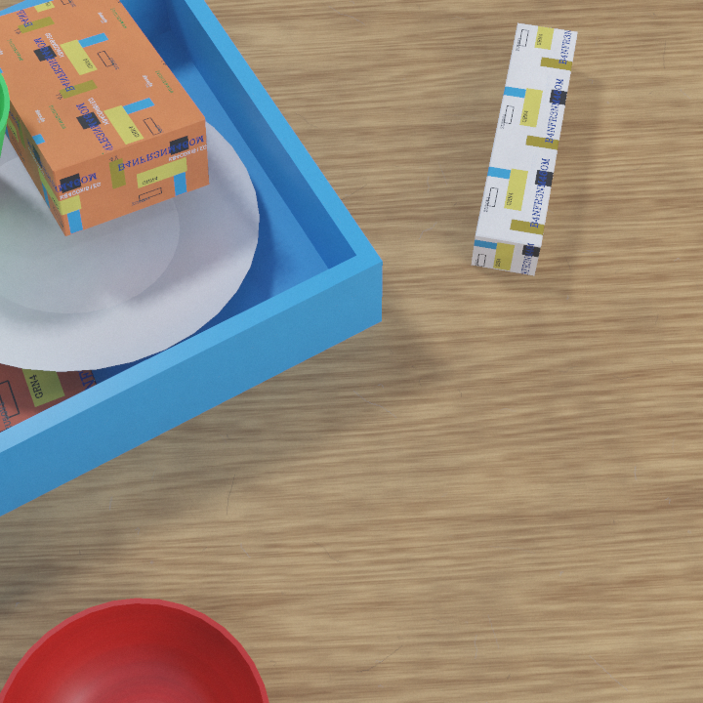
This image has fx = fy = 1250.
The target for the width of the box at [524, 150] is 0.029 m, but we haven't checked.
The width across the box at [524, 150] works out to 0.041 m.
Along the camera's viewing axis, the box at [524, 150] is 0.823 m out.
